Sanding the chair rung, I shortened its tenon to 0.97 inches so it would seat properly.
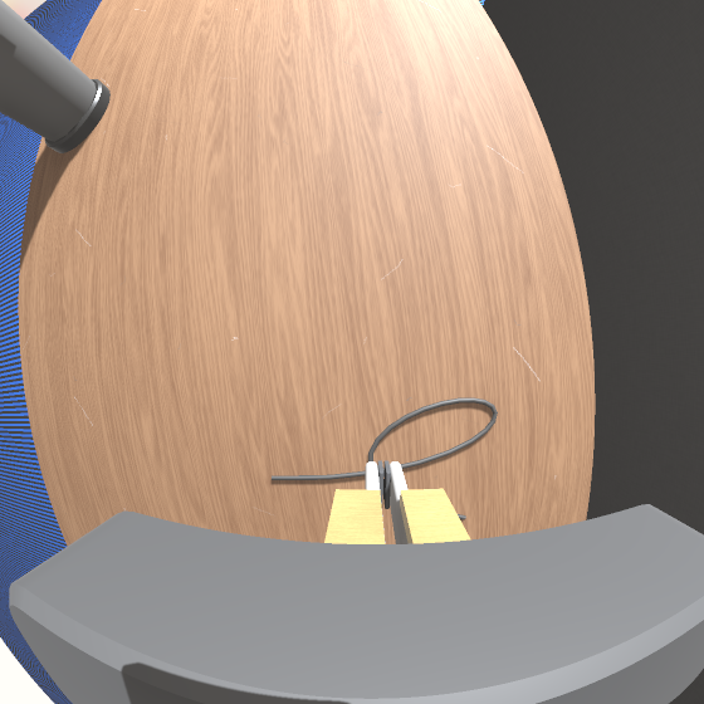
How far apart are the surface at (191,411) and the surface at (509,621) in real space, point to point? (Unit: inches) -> About 9.1 inches apart.
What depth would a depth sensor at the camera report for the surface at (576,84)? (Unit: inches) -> Its depth is about 16.7 inches.
